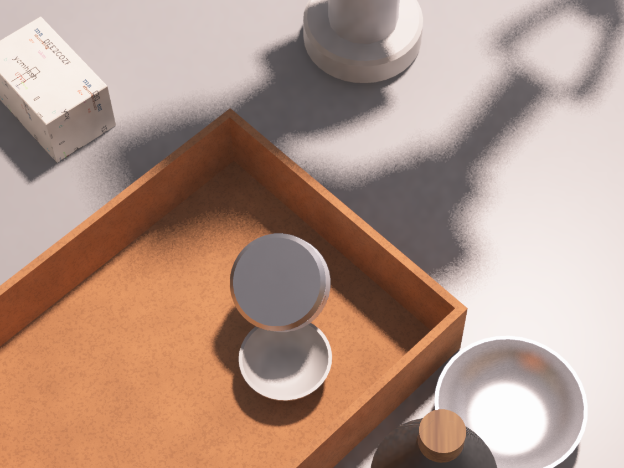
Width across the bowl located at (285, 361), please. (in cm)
The true width of the bowl located at (285, 361) is 8 centimeters.
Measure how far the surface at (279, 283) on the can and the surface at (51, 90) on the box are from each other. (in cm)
Straight-line distance, the surface at (279, 283) on the can to the surface at (51, 90) on the box: 31 centimeters.
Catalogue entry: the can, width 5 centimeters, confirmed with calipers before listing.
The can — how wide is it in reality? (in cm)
The can measures 5 centimeters across.
